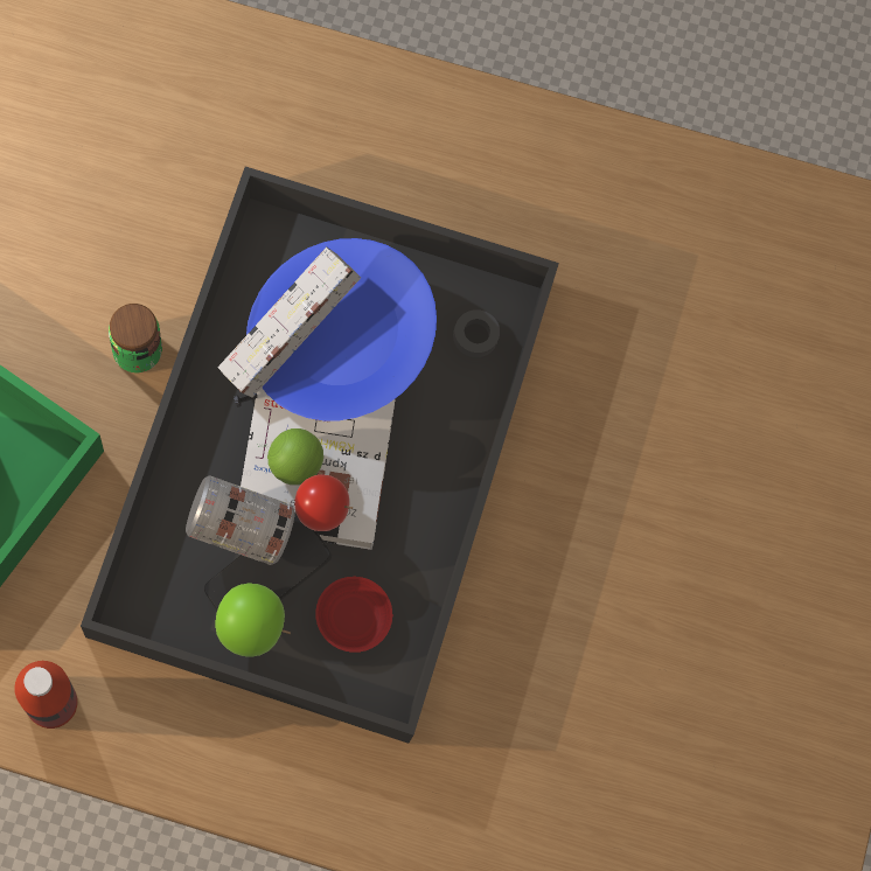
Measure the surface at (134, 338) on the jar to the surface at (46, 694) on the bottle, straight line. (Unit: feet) 1.4 ft
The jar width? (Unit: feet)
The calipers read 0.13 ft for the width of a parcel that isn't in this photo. 0.2 ft
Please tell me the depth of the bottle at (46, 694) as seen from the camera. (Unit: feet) 7.3 ft
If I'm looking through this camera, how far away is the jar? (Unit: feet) 7.8 ft
